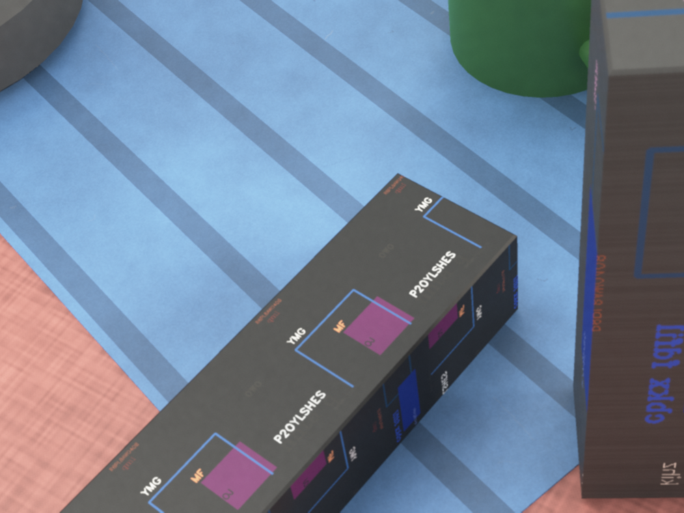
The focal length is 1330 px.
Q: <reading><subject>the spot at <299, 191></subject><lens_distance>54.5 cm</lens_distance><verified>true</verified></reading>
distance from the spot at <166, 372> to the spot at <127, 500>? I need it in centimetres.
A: 9
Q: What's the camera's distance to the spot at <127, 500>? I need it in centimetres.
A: 41.2
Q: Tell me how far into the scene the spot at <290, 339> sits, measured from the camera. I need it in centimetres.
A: 44.4
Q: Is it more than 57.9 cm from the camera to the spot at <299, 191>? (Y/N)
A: N.
